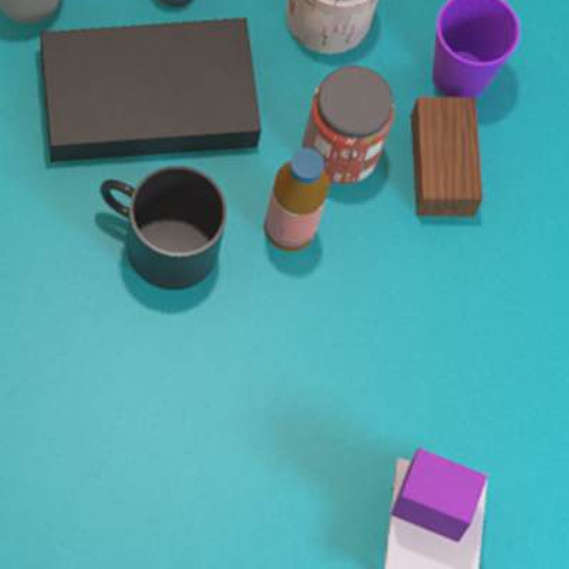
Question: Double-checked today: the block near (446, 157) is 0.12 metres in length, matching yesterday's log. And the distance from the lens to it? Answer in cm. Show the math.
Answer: Actual size: about 12.0 cm (given)
Endpoints: (443, 98), (450, 215)
Size in pixels = sqrt((450 - 443)^2 + (215 - 98)^2) = 117 px
Focal length: about 2430 px
Distance = focal length * actual size / size in pixels = 2430 * 12.0 / 117 = 249.2 cm
